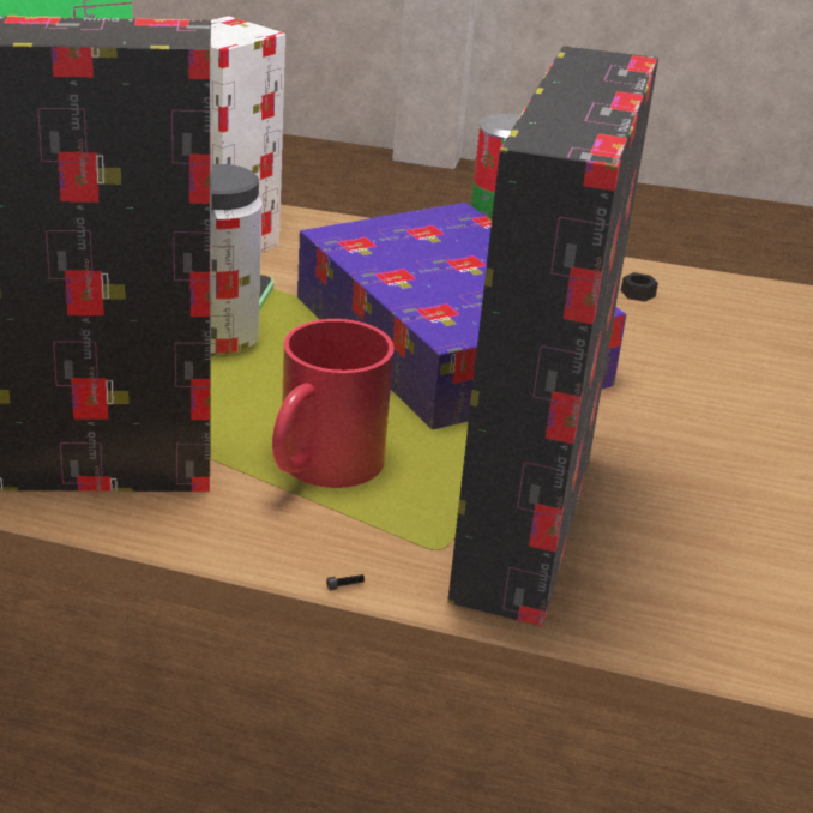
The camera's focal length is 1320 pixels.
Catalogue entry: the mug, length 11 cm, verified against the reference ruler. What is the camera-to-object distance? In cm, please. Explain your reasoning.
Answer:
Actual span ≈ 11.0 cm (from the question)
Edges: (325, 486), (339, 319)
Span in pixels = √((339 - 325)² + (486 - 319)²) = 168 px
Depth = focal length · actual span / span in pixels = 1320 · 11.0 / 168 = 86.4 cm
